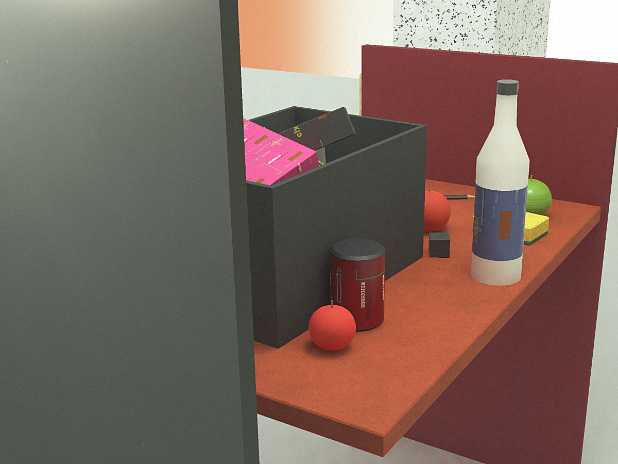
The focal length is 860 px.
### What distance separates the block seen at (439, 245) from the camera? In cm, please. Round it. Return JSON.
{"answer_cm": 140}

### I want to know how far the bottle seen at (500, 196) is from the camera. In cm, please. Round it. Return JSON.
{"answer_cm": 125}

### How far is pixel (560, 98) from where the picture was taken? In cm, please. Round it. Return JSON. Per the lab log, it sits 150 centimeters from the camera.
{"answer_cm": 150}

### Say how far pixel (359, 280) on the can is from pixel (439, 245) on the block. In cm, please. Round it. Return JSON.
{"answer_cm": 28}

